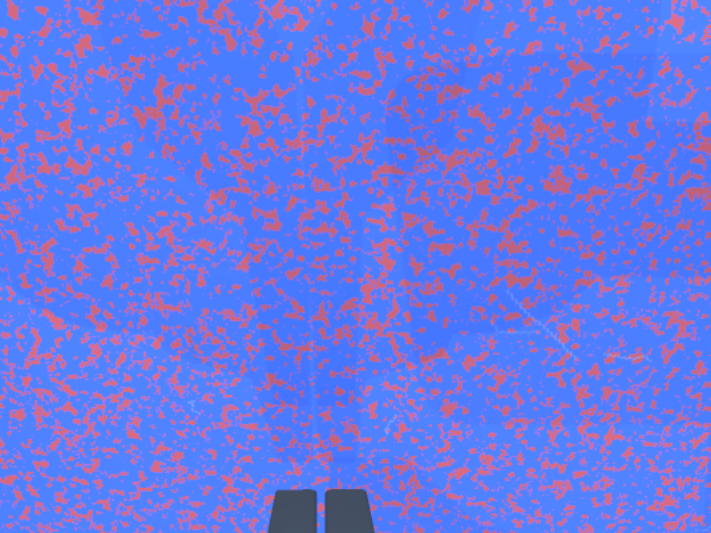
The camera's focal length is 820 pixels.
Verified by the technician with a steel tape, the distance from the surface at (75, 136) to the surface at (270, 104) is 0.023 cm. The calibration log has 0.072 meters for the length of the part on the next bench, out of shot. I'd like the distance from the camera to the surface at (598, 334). Estimated at 0.109 meters.
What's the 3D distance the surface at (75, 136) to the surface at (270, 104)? I think there's been a mix-up: it looks like 0.023 meters, not 0.023 cm.
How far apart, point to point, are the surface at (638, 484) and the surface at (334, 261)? Around 0.056 meters, point to point.
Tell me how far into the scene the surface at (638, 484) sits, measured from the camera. The surface at (638, 484) sits about 0.119 meters away.
